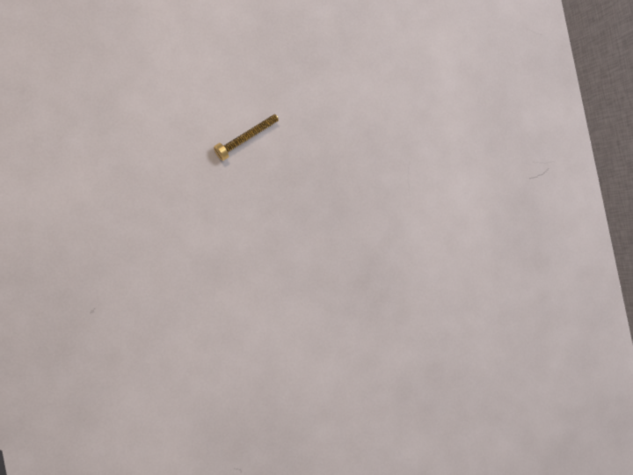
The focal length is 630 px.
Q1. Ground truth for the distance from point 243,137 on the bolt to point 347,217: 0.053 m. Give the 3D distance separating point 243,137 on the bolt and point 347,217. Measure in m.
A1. It's 0.053 m.

